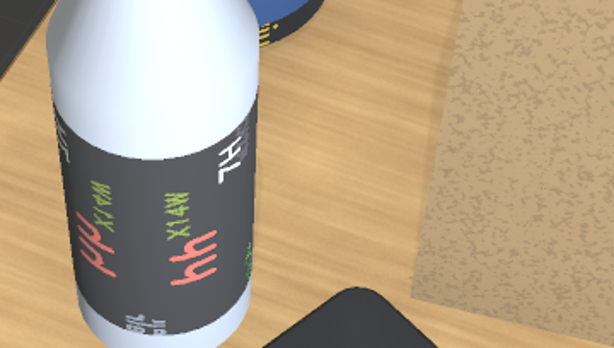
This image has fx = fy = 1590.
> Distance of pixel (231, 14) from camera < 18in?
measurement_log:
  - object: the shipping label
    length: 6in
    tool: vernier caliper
yes
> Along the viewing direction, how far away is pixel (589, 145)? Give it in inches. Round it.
~16in
